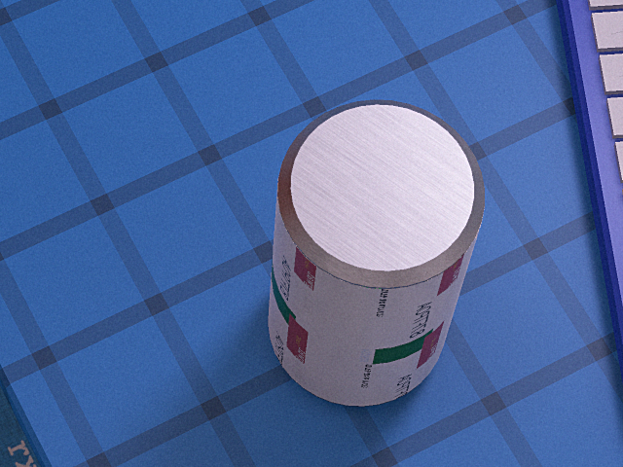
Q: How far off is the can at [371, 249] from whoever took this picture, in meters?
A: Close to 0.597 meters.
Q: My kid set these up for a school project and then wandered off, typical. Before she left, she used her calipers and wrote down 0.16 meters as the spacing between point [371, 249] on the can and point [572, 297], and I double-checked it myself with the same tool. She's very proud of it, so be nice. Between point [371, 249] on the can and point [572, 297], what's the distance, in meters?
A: It comes to 0.16 meters.
